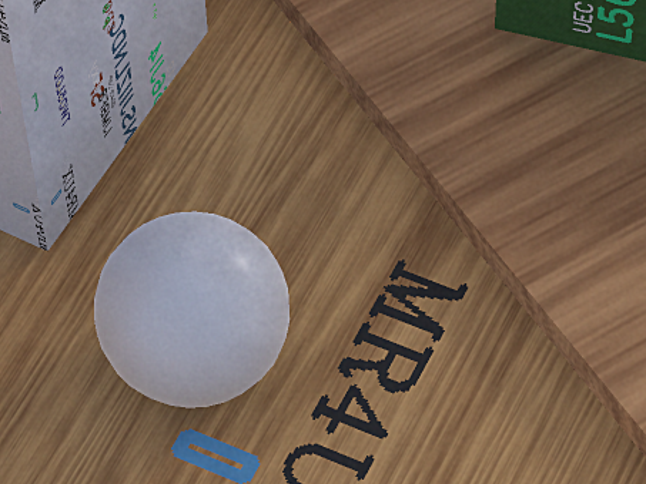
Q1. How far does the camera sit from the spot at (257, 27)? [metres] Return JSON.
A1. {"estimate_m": 0.624}

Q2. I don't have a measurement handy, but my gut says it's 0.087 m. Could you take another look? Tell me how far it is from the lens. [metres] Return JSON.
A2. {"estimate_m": 0.624}

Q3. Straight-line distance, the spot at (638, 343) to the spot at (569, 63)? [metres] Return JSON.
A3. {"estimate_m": 0.075}

